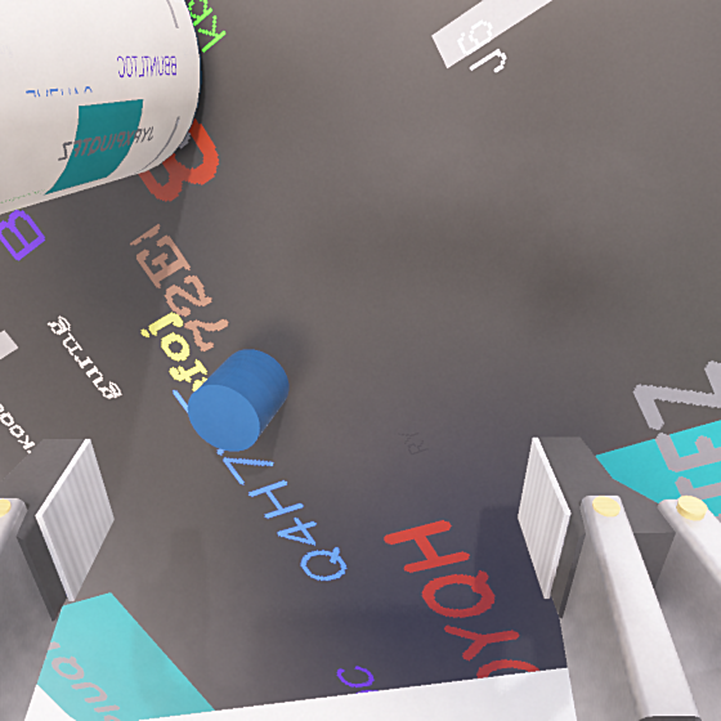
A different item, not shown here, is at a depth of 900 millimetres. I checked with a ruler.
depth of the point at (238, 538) 249 millimetres.
